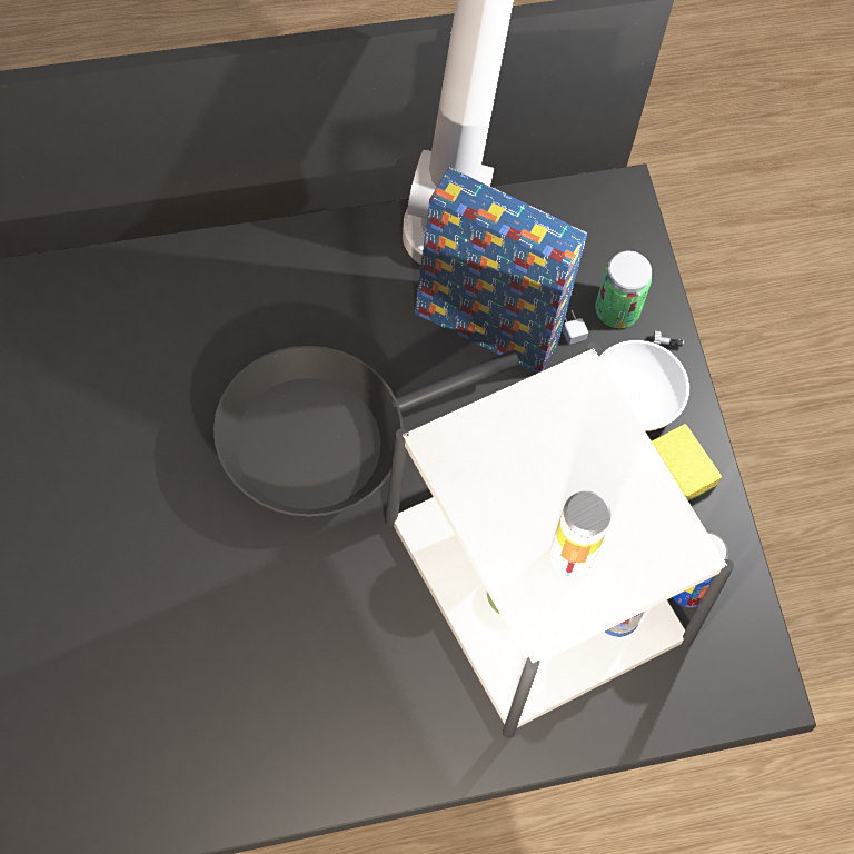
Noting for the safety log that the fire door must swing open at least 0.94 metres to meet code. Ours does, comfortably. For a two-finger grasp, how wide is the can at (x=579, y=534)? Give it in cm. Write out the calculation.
Depth ≈ 227.0 cm
Endpoints: (557, 526), (602, 541)
Span in pixels = √((602 − 557)² + (541 − 526)²) = 47 px
Focal length ≈ 2080 px
Real span = depth × span in pixels ÷ focal length = 227.0 × 47 ÷ 2080 = 5.1 cm
